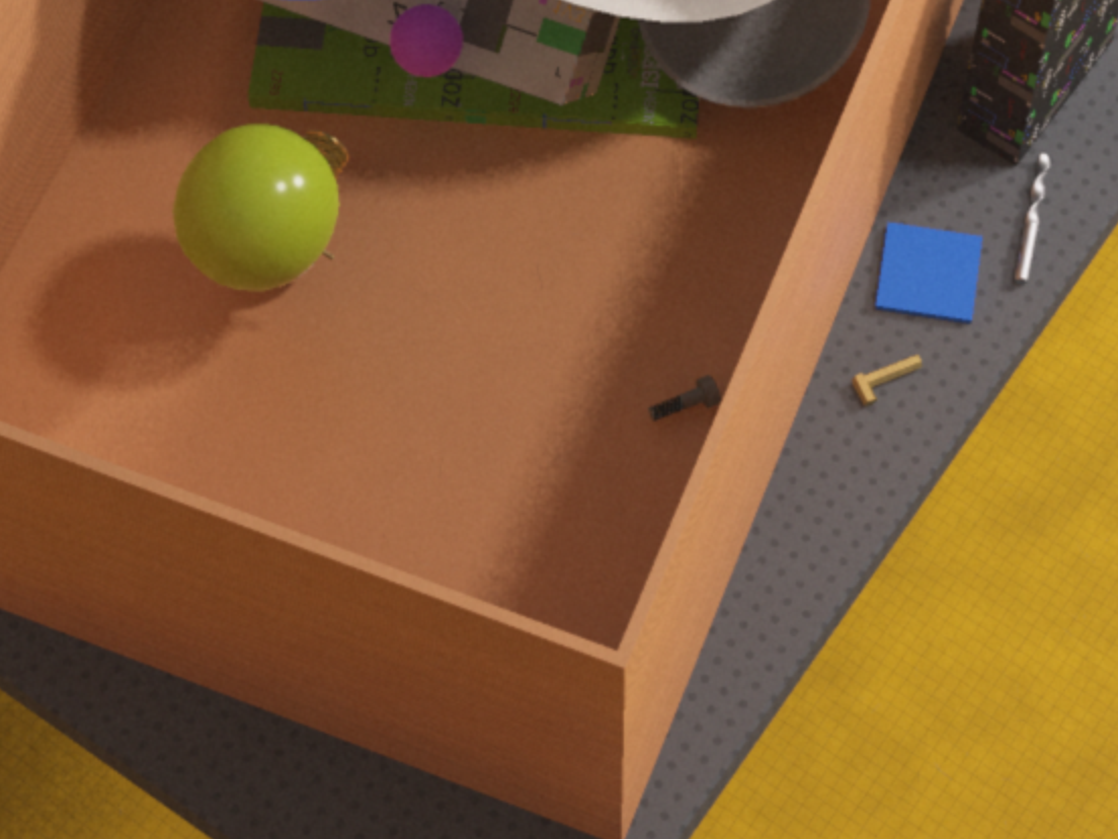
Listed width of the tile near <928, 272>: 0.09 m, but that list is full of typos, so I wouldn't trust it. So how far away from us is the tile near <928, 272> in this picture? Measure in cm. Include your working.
True span: about 4.8 cm
Edge pixels: (881, 266), (975, 279)
Apparent span = sqrt((975 - 881)^2 + (279 - 266)^2) = 95 px
Focal length: about 3080 px
Distance from the camera = focal length * true span / apparent span = 3080 * 4.8 / 95 = 155.6 cm
